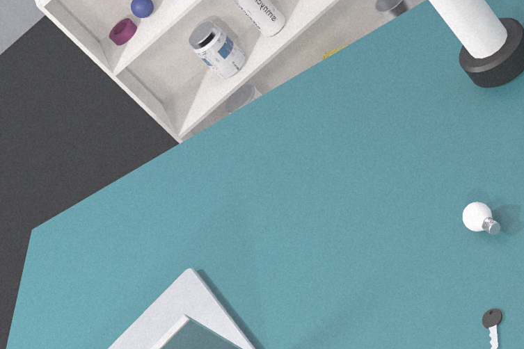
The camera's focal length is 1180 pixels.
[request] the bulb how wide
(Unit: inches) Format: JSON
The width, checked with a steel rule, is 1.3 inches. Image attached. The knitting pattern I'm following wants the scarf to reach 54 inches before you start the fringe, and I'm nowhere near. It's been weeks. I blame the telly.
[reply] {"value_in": 1.3}
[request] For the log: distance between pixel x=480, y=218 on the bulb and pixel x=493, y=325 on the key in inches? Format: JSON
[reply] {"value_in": 4.6}
